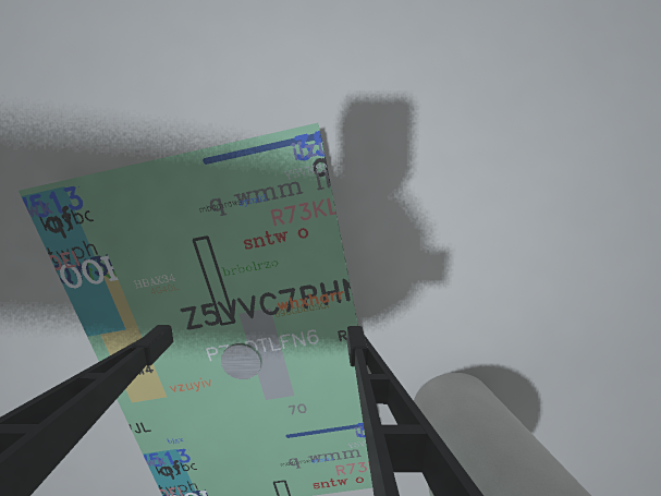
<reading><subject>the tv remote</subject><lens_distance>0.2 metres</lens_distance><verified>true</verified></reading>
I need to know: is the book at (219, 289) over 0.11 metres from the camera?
Yes.
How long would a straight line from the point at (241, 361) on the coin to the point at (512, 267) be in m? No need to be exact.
0.17
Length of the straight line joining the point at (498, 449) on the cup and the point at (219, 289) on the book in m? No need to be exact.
0.16
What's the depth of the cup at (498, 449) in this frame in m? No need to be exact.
0.13
